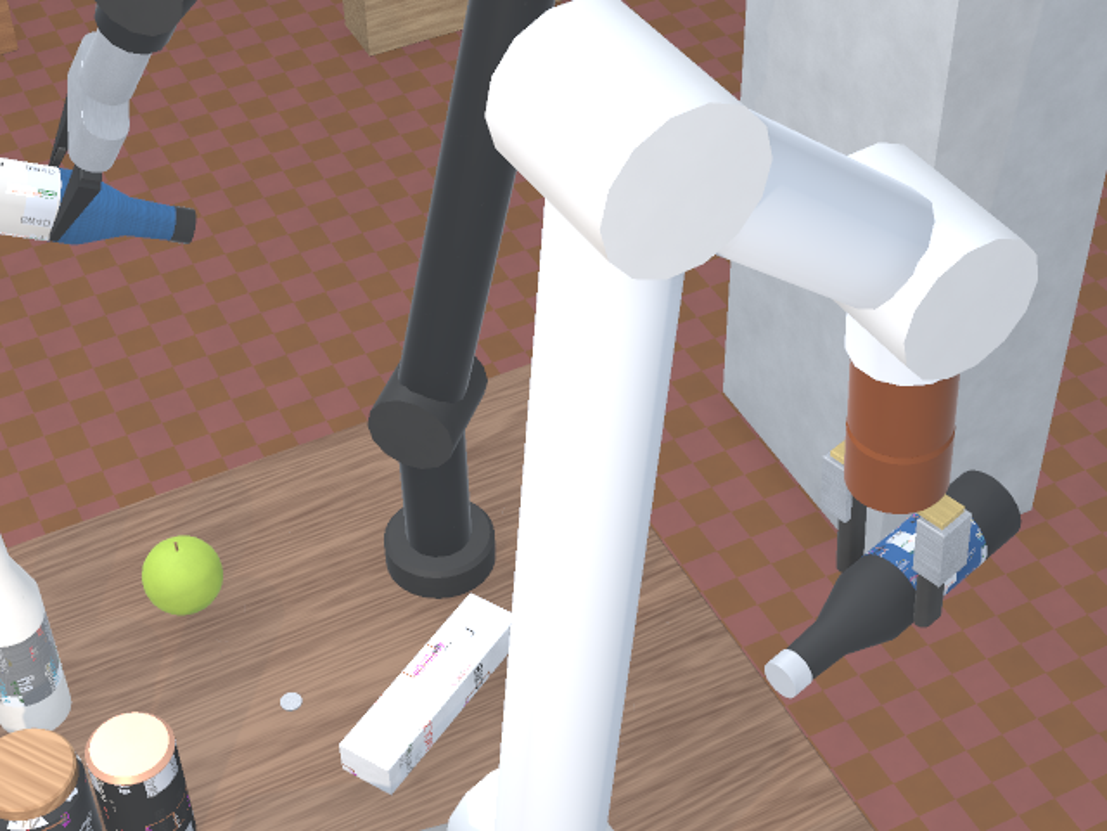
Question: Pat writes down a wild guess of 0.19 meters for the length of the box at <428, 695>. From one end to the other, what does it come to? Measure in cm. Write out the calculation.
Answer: Depth ~ 162.5 cm
Edges: (359, 776), (499, 607)
Apparent size = sqrt((499 - 359)**2 + (776 - 607)**2) = 219 px
Focal length ~ 2000 px
True size = depth * apparent size / focal length = 162.5 * 219 / 2000 = 17.8 cm
